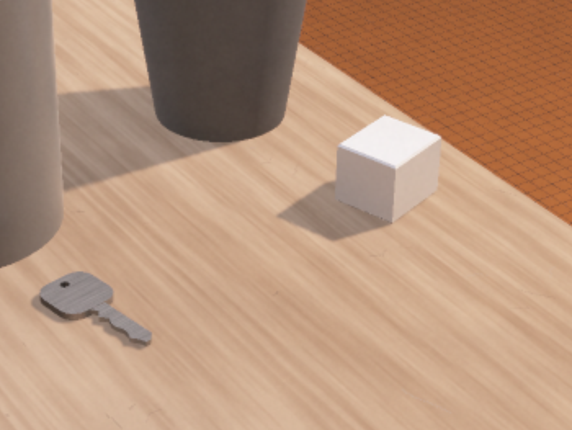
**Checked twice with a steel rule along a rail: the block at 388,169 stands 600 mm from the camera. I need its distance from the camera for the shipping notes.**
600 mm

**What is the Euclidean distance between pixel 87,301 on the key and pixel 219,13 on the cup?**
129 mm

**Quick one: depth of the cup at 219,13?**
620 mm

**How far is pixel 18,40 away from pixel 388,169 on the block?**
144 mm

